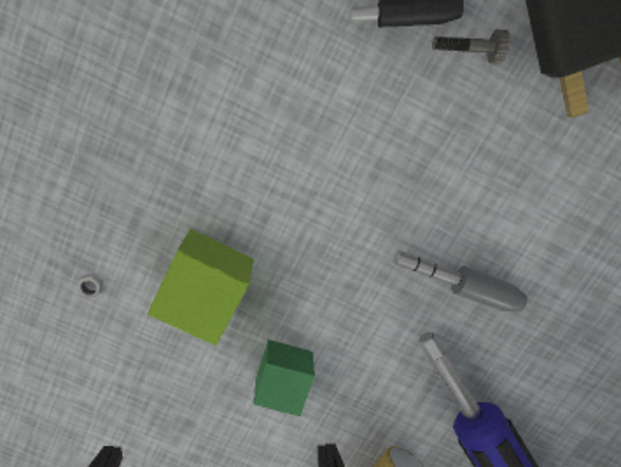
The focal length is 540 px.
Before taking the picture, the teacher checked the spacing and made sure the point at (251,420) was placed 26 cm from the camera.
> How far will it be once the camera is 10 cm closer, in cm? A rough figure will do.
16 cm
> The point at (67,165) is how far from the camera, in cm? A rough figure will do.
22 cm
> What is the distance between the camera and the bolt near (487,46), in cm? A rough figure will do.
21 cm
